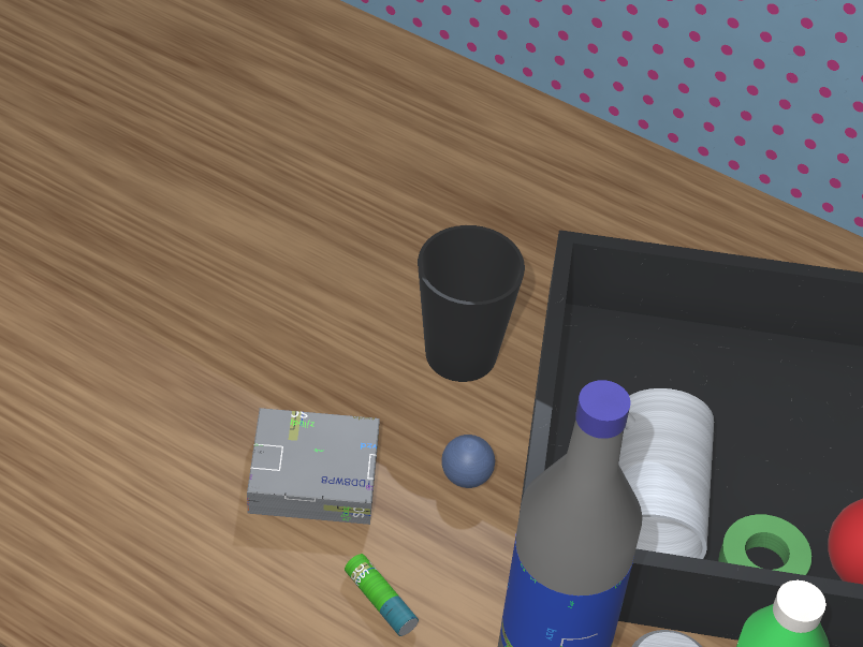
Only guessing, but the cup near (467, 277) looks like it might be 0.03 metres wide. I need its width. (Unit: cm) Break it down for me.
Depth: about 146.4 cm
Opposite edges: (421, 303), (513, 303)
Span in pixels = 513 - 421 = 92 px
Focal length: about 1950 px
Physical span = depth * span in pixels / focal length = 146.4 * 92 / 1950 = 6.9 cm
